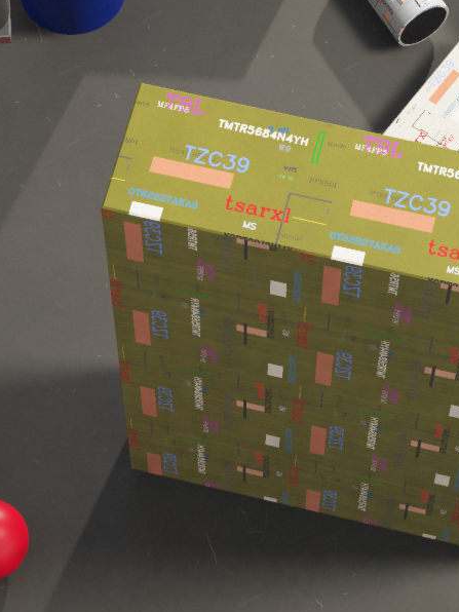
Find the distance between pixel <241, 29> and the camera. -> Roughly 48.5 in.
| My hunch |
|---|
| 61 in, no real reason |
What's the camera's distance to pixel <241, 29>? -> Roughly 48.5 in.
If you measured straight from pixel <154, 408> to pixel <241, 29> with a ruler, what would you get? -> Roughly 11.2 in.
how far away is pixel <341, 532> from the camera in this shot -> Roughly 43.4 in.
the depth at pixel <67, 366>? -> Roughly 45 in.
